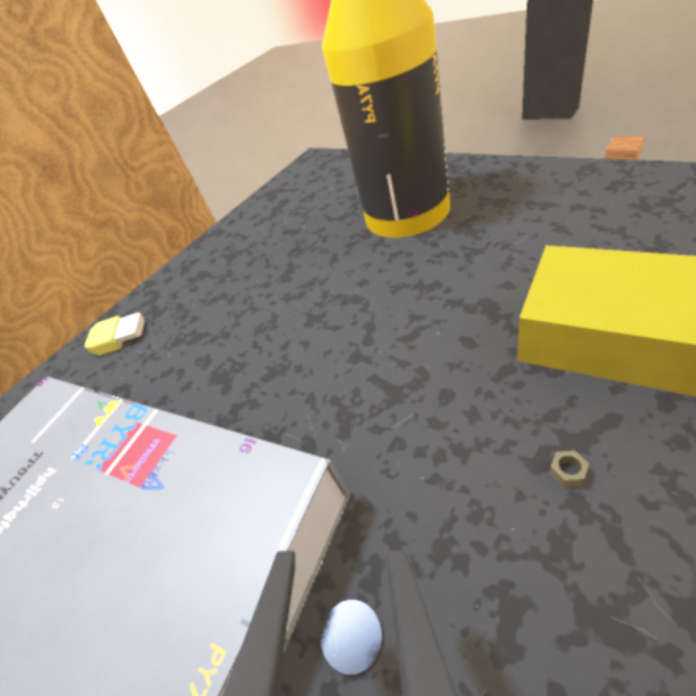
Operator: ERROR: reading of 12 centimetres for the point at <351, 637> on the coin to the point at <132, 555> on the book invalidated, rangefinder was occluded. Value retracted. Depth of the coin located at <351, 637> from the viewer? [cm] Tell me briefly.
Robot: 15.8 centimetres or so.
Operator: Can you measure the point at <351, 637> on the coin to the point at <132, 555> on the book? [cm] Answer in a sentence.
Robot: The distance is about 9.2 centimetres.
